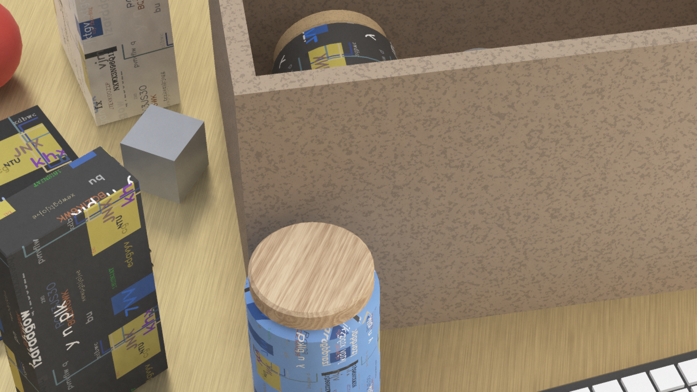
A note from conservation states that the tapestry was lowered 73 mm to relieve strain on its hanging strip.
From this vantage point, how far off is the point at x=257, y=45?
roughly 1183 mm

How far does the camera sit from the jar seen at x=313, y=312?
roughly 893 mm

